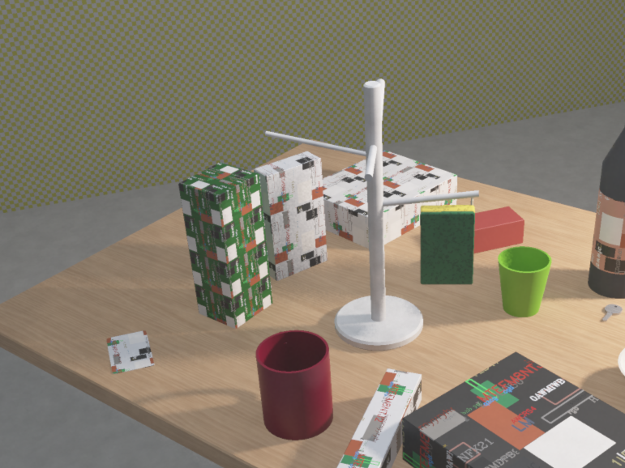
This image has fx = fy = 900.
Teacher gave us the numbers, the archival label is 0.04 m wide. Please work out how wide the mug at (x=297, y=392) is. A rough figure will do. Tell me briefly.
Measured across, the mug at (x=297, y=392) comes to 0.08 m.
